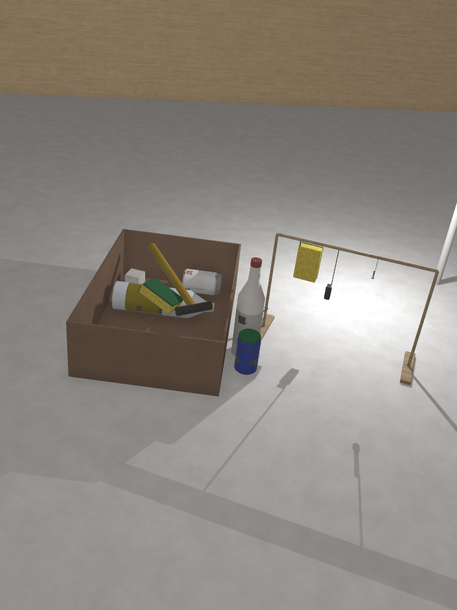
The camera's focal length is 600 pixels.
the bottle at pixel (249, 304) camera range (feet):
5.4
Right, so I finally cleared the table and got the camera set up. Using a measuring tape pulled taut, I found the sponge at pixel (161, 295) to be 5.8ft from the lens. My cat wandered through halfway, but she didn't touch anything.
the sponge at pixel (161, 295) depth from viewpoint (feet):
5.8
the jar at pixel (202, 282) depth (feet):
6.5
